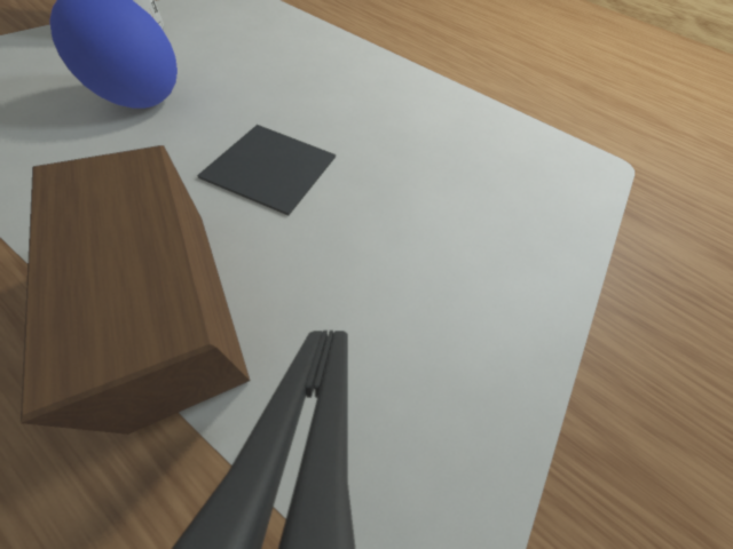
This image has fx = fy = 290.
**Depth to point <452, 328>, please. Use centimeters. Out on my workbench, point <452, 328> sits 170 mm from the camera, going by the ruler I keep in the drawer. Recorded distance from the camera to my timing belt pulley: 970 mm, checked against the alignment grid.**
17 centimeters

